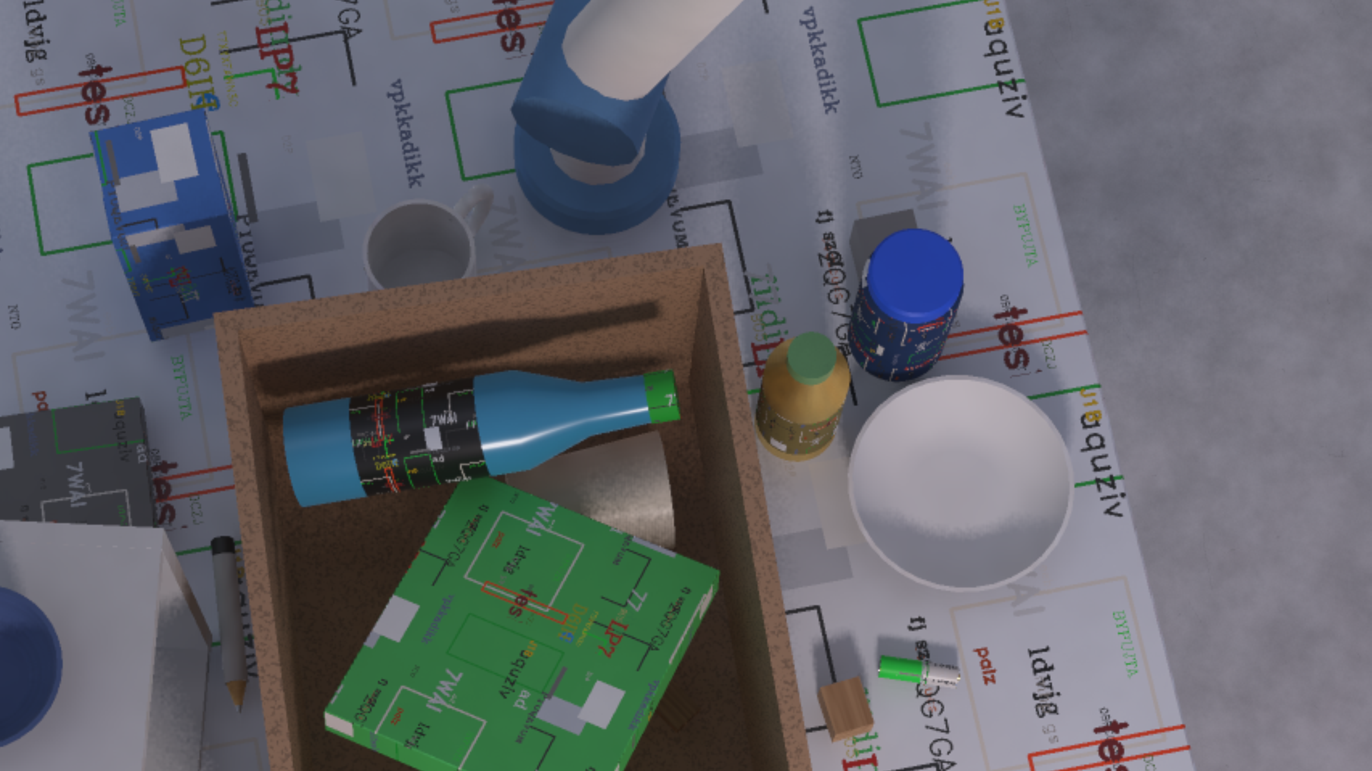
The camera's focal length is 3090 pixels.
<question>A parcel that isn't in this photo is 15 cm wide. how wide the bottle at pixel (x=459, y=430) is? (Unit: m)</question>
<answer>0.06</answer>
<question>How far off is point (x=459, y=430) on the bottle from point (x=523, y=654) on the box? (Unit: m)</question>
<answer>0.14</answer>
